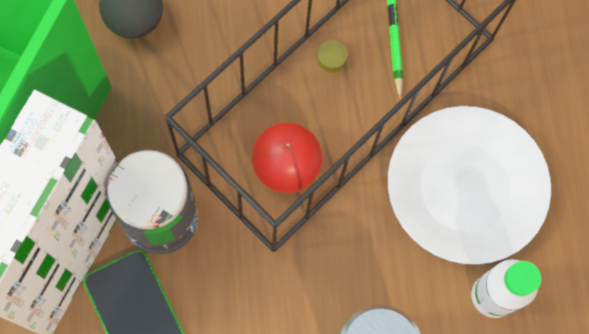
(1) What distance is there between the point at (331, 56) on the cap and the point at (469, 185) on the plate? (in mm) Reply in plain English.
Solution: About 198 millimeters.
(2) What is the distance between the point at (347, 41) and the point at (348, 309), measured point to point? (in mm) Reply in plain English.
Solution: I get 289 millimeters.
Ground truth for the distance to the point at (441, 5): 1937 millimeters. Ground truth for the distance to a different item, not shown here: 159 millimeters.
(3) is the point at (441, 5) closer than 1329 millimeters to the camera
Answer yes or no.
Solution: No
